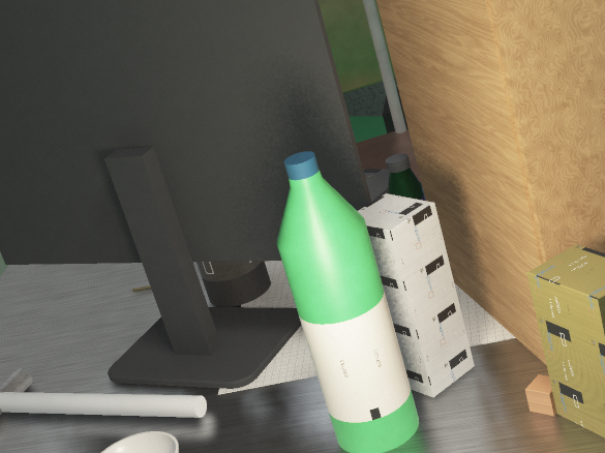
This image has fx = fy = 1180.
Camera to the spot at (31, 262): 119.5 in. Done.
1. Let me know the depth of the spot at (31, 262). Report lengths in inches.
119.5 in
